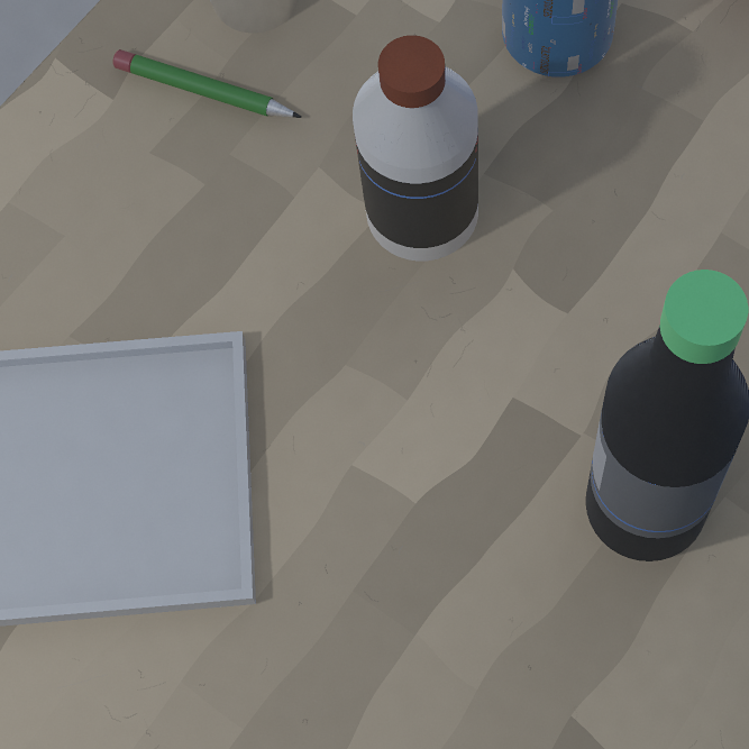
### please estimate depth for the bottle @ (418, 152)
Approx. 29.6 in.

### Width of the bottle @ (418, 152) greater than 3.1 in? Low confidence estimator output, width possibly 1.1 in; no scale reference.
No.

